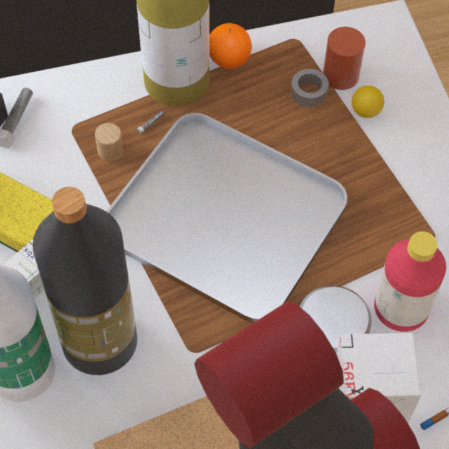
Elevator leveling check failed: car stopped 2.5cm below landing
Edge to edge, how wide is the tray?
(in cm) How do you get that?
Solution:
Depth ≈ 132.8 cm
Edges: (140, 167), (311, 261)
Apparent size = √((311 − 140)² + (261 − 167)²) = 195 px
Focal length ≈ 1080 px
Actual size = depth × apparent size ÷ focal length = 132.8 × 195 ÷ 1080 = 24.0 cm
